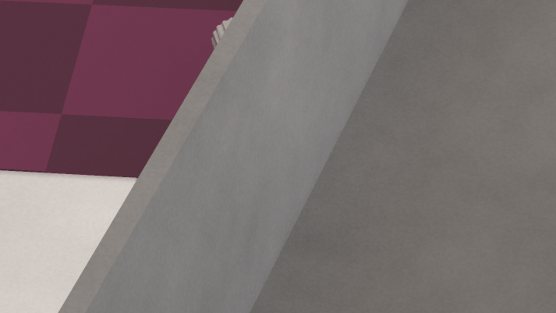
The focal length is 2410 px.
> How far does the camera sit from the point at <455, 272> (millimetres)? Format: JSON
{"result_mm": 528}
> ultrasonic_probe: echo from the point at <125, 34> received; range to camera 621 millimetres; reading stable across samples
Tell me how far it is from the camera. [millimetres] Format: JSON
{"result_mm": 621}
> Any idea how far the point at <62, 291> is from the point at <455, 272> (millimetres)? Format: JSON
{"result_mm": 89}
